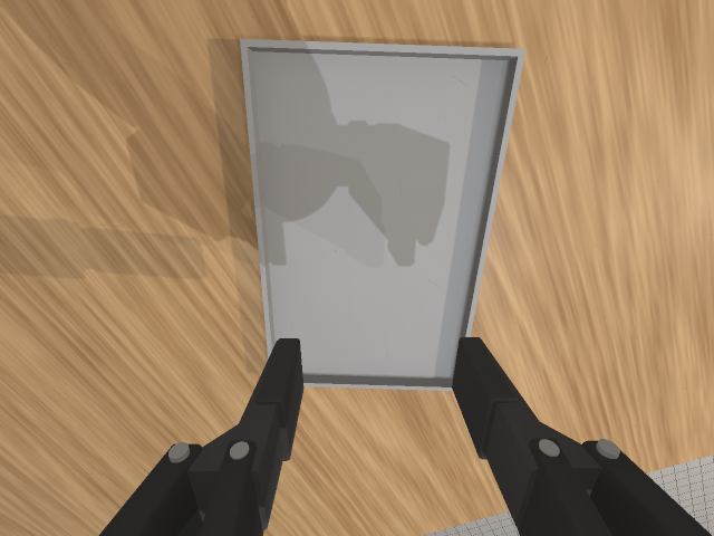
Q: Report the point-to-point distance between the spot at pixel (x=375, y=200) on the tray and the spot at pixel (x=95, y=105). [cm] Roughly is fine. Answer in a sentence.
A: My estimate is 16 centimetres.
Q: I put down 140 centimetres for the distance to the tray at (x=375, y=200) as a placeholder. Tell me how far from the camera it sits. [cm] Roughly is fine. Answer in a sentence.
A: I'd estimate 19 centimetres.
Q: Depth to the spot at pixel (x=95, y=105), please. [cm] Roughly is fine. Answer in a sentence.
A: That's 17 centimetres.
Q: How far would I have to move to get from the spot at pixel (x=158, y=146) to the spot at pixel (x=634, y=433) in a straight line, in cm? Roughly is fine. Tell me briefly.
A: Straight line: 40 centimetres.
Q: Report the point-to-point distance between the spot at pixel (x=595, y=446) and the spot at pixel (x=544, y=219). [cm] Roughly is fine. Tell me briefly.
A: Straight line: 15 centimetres.
